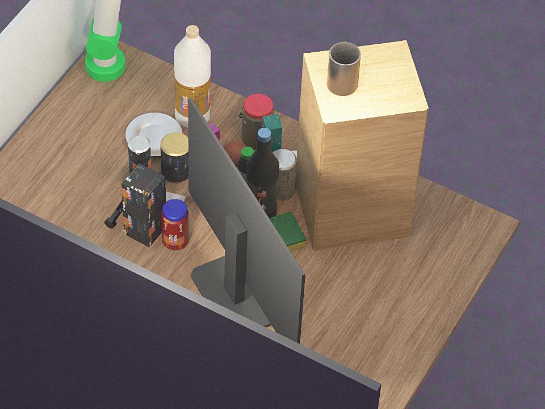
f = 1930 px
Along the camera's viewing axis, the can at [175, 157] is 15 ft out.
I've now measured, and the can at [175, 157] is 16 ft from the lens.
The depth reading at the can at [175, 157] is 16 ft.
